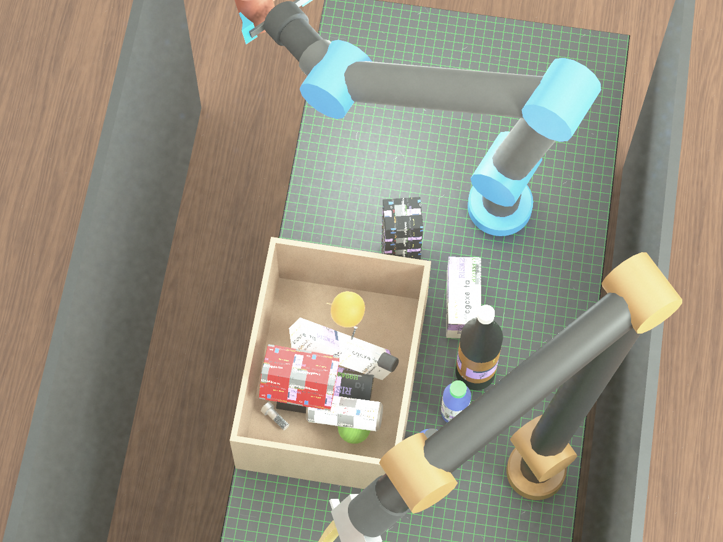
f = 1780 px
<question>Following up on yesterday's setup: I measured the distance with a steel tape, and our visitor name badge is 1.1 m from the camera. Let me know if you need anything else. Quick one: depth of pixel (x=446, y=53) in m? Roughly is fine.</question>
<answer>3.7 m</answer>
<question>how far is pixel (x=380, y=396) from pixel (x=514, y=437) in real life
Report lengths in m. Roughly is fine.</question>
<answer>0.3 m</answer>
